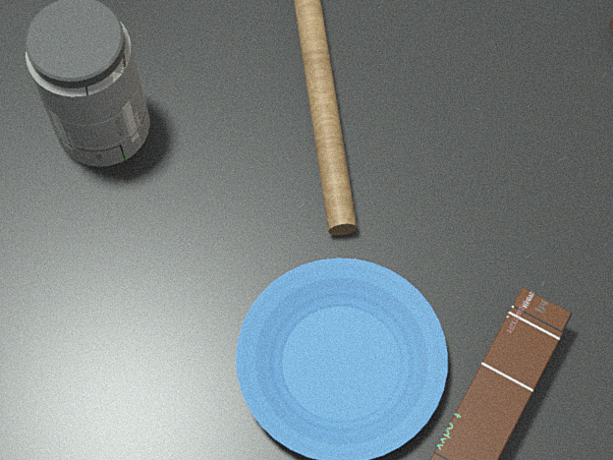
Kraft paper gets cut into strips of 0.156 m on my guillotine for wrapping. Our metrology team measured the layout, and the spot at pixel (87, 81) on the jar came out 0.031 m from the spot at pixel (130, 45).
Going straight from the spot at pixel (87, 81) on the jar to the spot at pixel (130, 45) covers 0.031 m.
